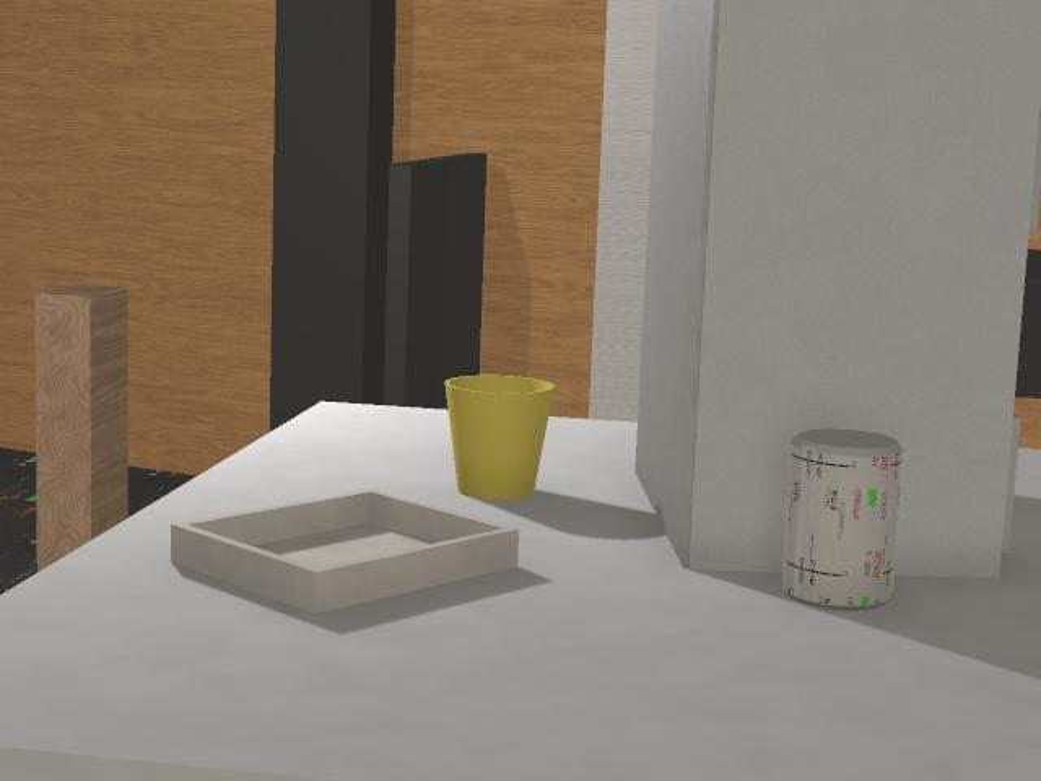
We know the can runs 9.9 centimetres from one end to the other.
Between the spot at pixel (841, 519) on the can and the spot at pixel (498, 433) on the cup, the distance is 29.6 centimetres.
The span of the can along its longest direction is 9.9 centimetres.
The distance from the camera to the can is 94.6 centimetres.
